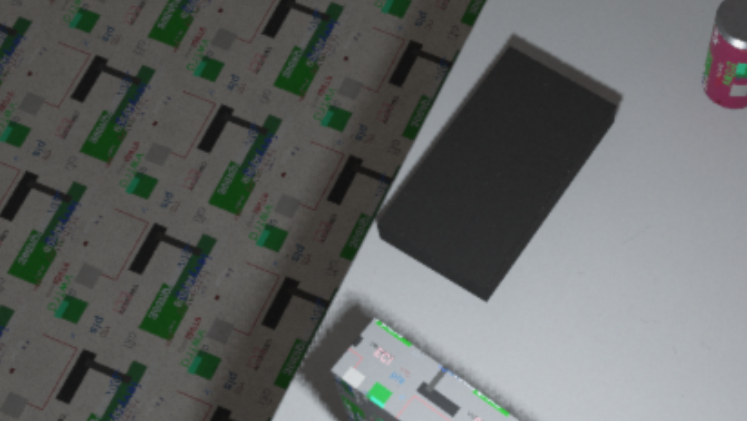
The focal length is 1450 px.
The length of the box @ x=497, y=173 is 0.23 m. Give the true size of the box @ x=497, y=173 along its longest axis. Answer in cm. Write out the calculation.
True size ~ 23.0 cm, as given
So the length is 23.0 cm.
